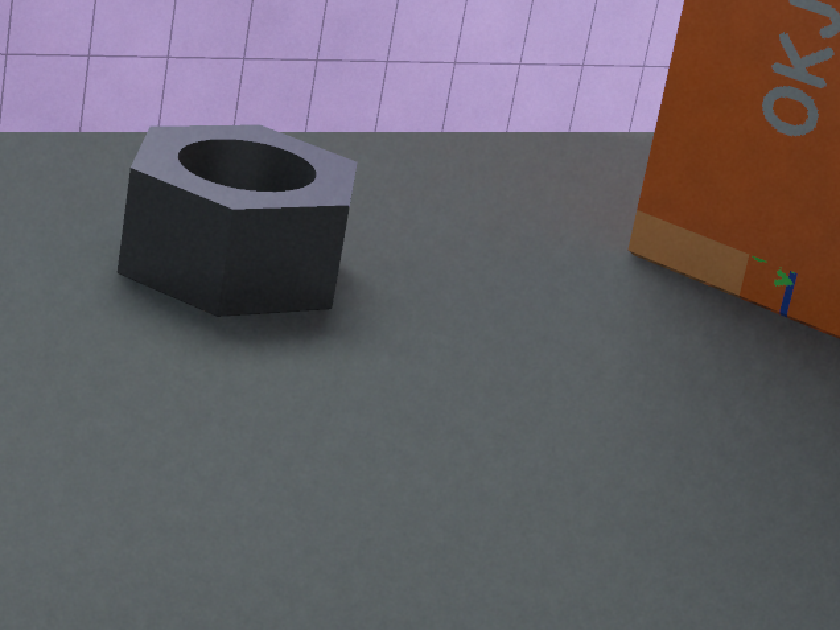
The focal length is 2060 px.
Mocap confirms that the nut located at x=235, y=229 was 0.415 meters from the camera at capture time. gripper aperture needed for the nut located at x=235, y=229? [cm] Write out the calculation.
Depth = 41.5 cm (as stated)
Opposite edges: (126, 202), (343, 238)
Apparent size = sqrt((343 - 126)^2 + (238 - 202)^2) = 220 px
Real size = depth * apparent size / focal length = 41.5 * 220 / 2060 = 4.4 cm
